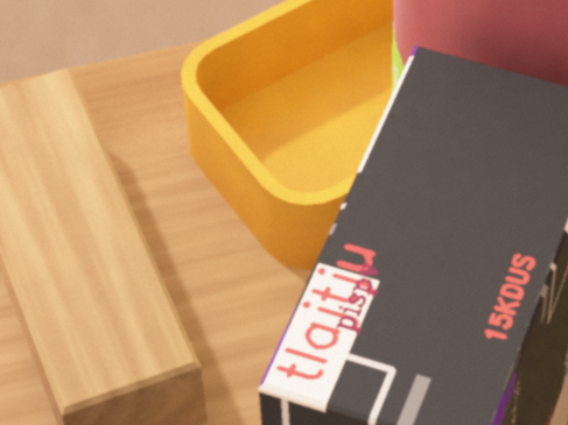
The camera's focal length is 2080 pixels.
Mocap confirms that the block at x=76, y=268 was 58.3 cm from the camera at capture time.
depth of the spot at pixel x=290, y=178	63.5 cm
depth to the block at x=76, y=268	58.3 cm
